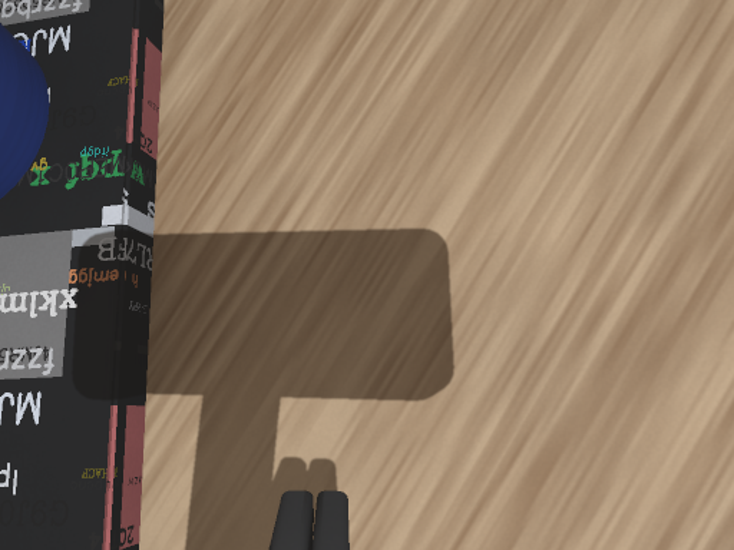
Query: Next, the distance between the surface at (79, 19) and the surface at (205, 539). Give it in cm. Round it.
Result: 13
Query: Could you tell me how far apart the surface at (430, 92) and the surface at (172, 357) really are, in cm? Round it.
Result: 9
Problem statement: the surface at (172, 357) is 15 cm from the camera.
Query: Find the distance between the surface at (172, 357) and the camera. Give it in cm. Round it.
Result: 15
